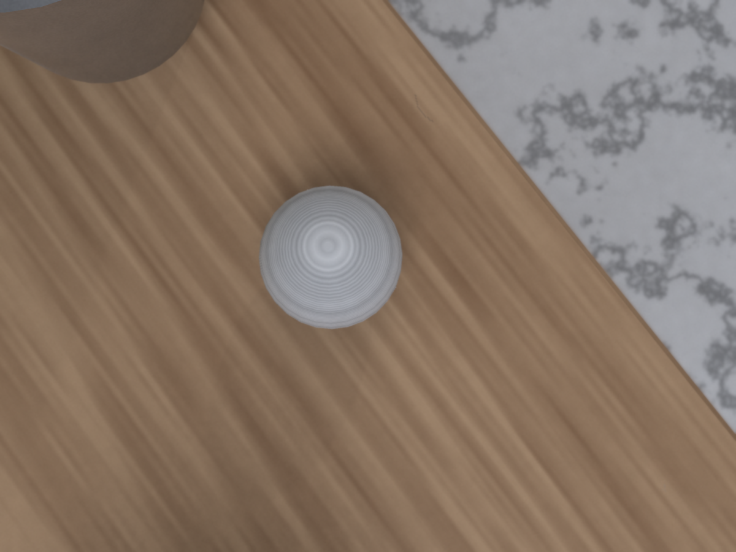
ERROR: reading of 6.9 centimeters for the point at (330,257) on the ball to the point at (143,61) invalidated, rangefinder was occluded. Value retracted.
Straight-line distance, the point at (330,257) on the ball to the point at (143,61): 8.8 centimeters.
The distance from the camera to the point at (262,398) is 29.2 centimeters.
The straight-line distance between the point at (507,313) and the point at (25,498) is 15.1 centimeters.
